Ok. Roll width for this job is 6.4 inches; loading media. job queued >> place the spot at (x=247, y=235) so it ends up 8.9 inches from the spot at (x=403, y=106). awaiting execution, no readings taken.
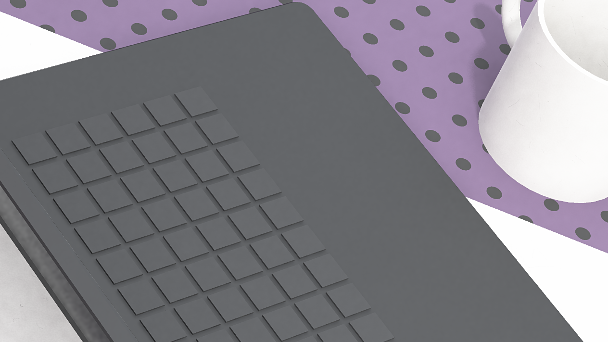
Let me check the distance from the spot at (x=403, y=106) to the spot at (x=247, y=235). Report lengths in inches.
~6 inches
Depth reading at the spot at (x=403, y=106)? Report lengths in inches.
About 50.4 inches from the camera.
